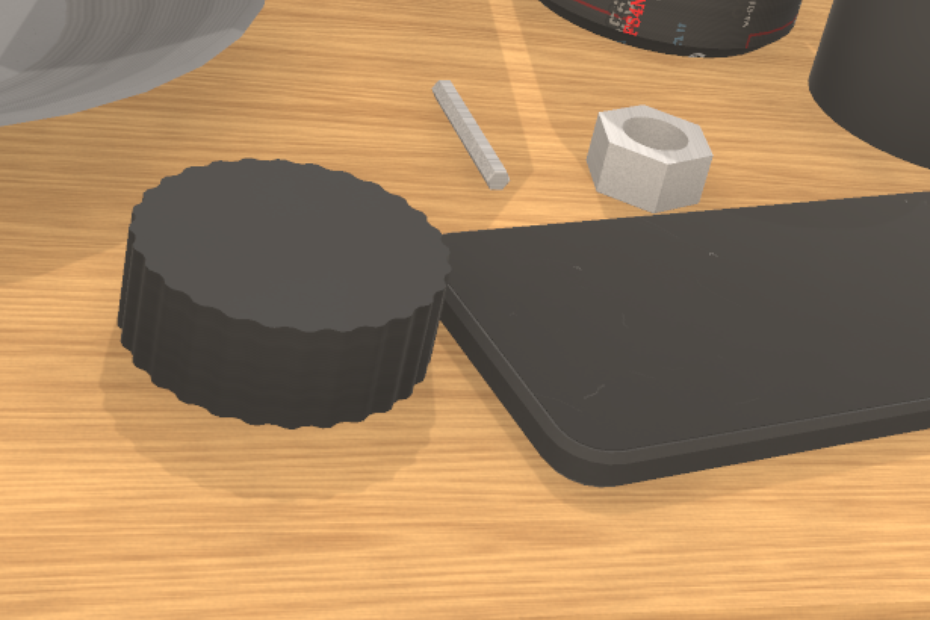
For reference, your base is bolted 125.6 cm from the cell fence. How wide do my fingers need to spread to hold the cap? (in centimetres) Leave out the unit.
5.7
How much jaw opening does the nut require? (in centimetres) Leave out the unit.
2.8
